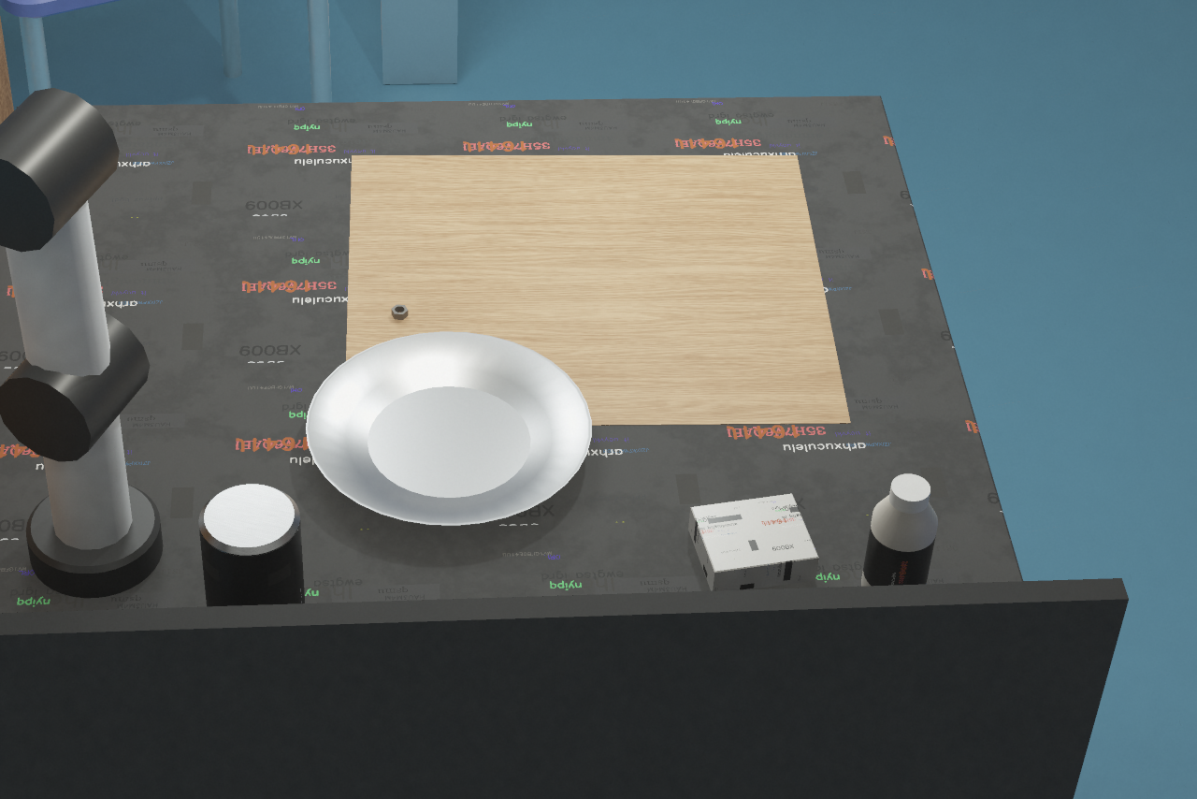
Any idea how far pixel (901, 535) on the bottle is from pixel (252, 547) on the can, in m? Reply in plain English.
roughly 0.49 meters
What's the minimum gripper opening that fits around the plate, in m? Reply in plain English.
I'd say 0.23 meters.
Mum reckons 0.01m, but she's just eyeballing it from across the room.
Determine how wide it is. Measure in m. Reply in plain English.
Maybe 0.23 meters.
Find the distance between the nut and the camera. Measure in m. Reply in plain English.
It's 2.12 meters away.
